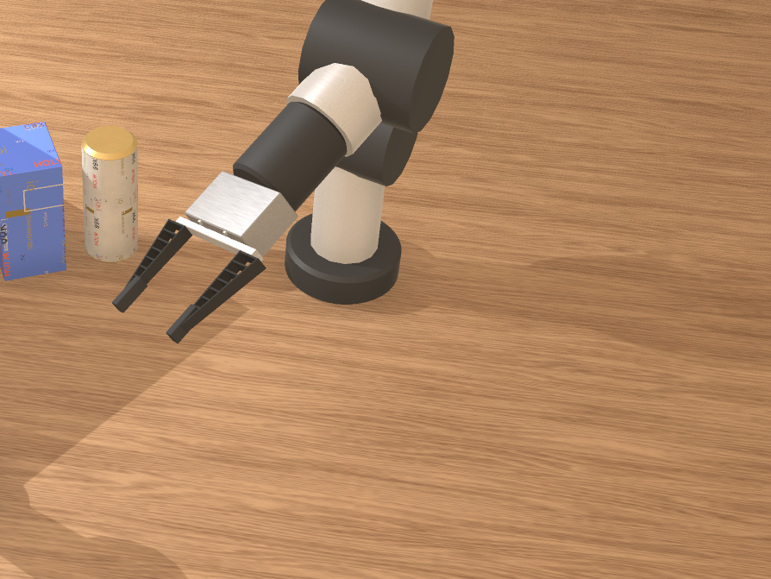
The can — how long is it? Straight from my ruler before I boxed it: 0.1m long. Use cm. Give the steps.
True size ≈ 10.0 cm, as given
There's nothing to calculate: the length is 10.0 cm.
